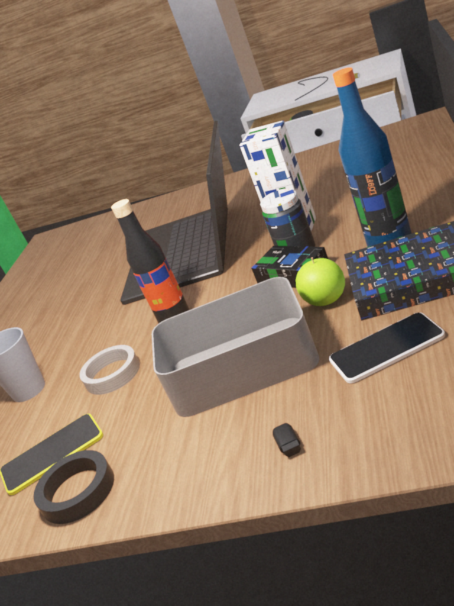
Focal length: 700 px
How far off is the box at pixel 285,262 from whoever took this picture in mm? Approx. 1175 millimetres
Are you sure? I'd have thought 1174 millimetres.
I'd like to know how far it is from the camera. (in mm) Approx. 1175 millimetres
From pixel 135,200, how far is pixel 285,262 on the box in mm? Approx. 3337 millimetres
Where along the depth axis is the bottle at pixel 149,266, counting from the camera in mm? Approx. 1143 millimetres
